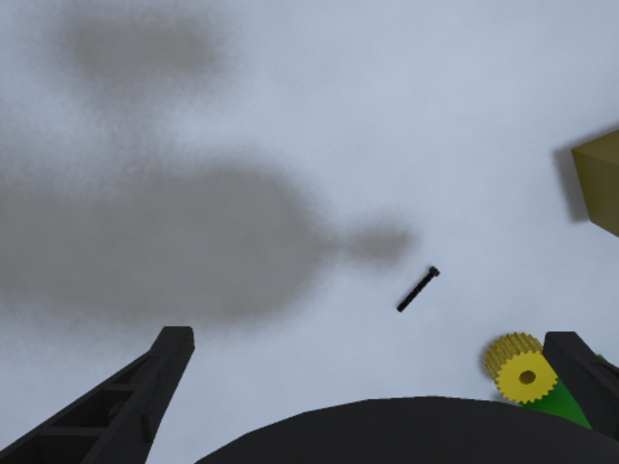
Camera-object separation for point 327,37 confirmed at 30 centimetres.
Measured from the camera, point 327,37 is 30 centimetres away.
